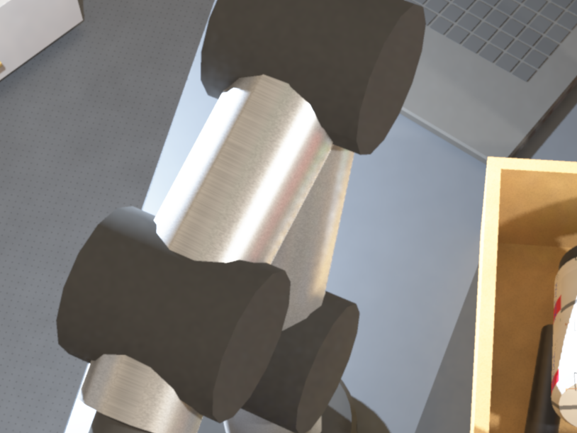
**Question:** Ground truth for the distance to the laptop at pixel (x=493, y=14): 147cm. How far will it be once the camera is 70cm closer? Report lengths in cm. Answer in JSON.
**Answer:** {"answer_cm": 77}

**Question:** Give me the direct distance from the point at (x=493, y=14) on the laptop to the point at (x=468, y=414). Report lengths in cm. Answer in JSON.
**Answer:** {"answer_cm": 41.6}

